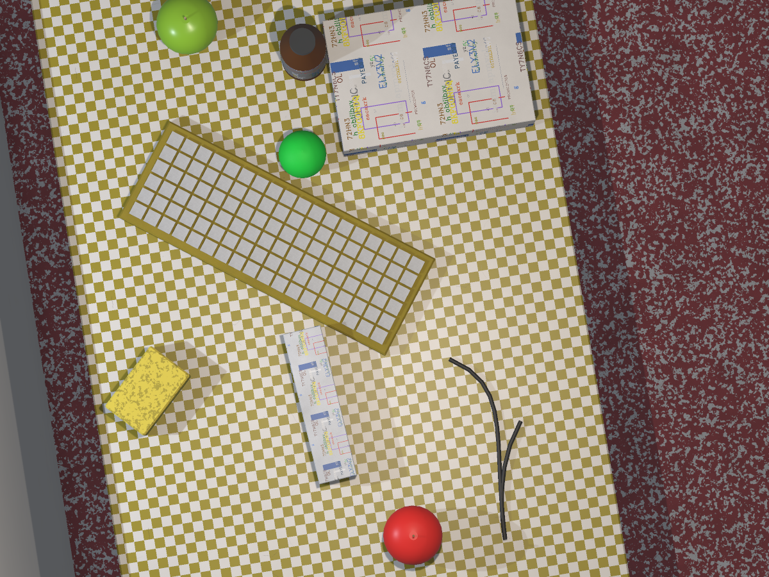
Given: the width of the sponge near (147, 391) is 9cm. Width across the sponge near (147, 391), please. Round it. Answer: 9cm
